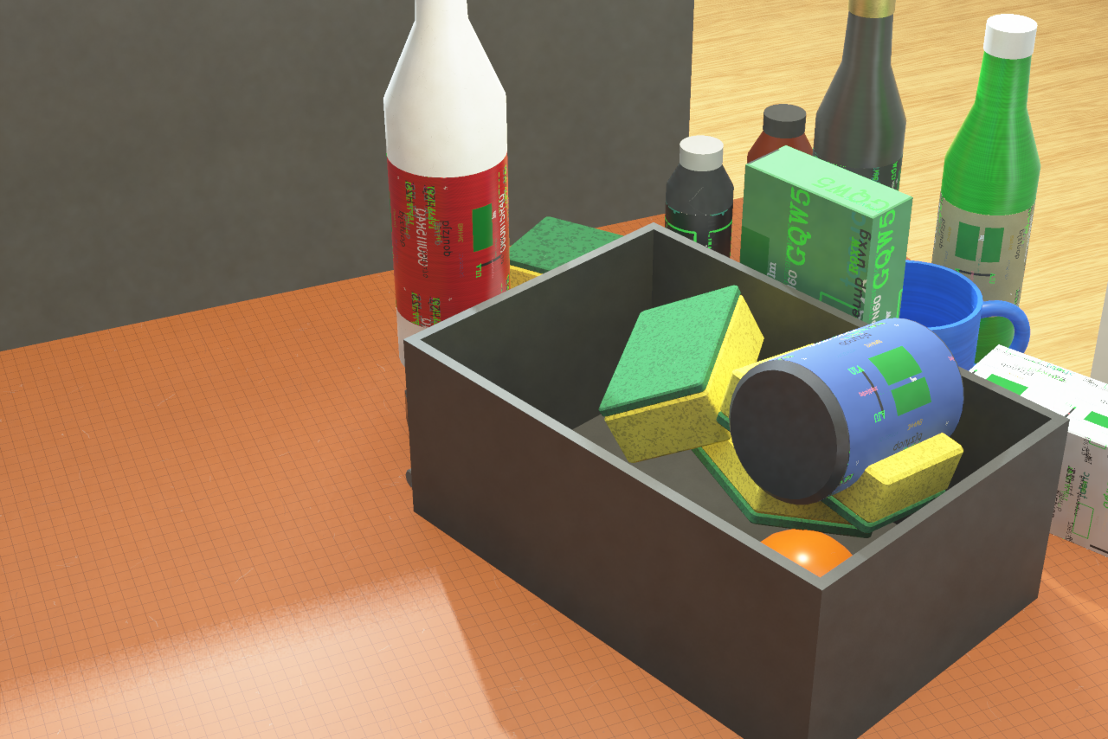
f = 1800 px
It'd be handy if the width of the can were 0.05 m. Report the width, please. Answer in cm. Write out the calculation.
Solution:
Depth ≈ 88.9 cm
Edge pixels: (822, 341), (868, 466)
Size in pixels = √((868 − 822)² + (466 − 341)²) = 133 px
True size = depth × size in pixels ÷ focal length = 88.9 × 133 ÷ 1800 = 6.6 cm
